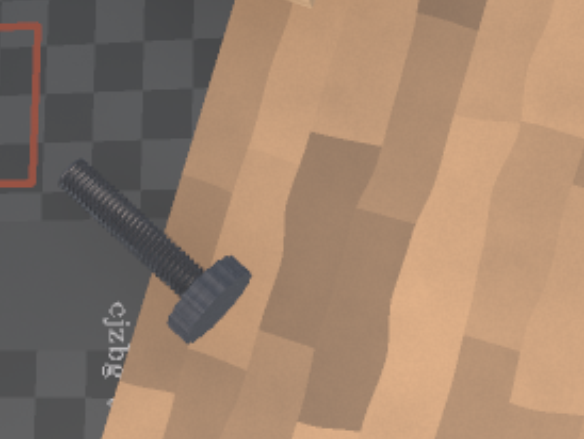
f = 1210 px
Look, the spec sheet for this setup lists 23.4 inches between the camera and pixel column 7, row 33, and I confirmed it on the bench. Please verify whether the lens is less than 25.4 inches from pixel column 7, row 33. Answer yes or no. yes
